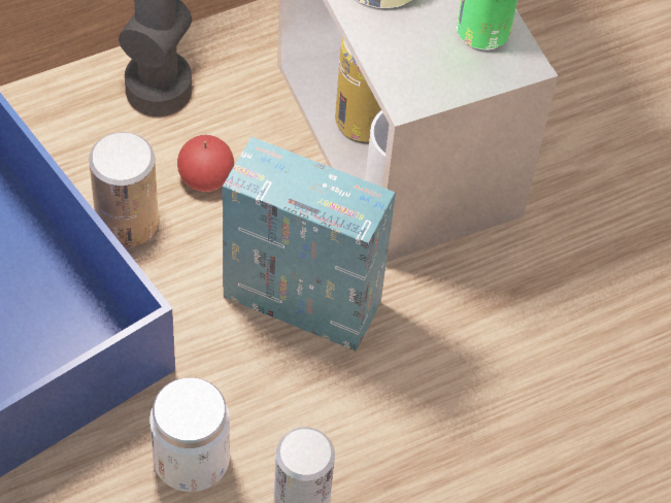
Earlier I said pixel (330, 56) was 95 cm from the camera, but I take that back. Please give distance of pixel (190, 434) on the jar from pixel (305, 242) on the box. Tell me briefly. It comes to 21 cm.
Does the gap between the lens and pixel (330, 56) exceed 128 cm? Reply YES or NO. YES
